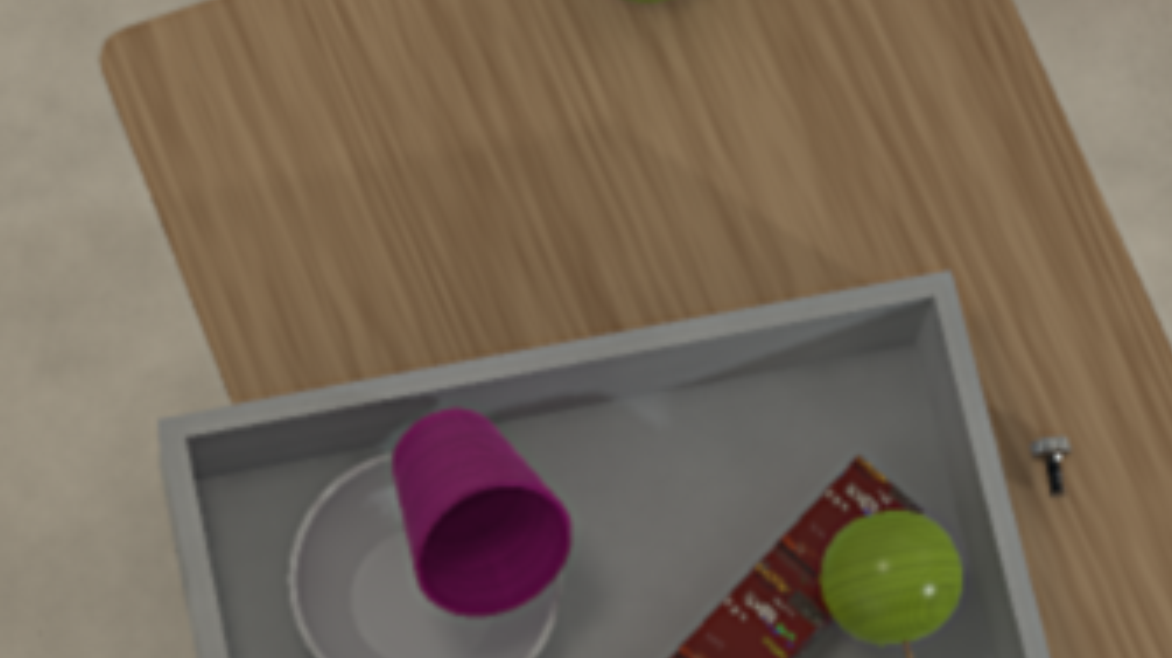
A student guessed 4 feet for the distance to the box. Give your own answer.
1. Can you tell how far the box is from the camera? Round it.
7 feet
